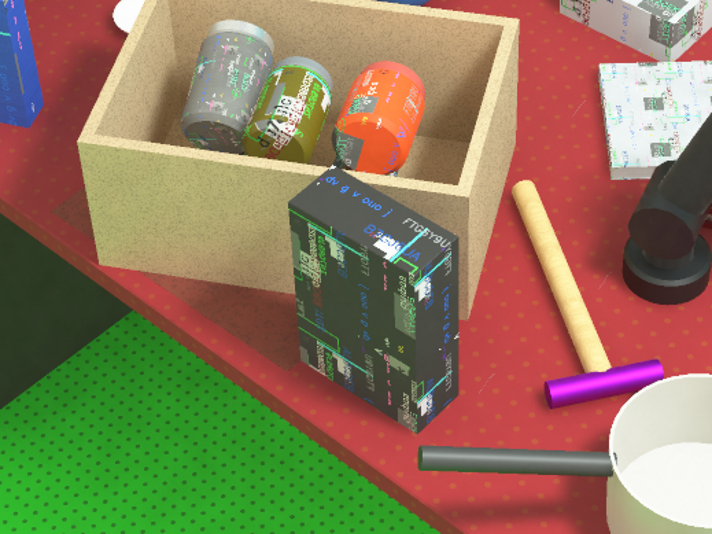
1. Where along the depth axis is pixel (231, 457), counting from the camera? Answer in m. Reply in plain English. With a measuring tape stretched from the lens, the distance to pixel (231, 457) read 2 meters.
Using the given value, 2 meters.
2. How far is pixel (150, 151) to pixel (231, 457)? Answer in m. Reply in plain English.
It comes to 0.6 meters.
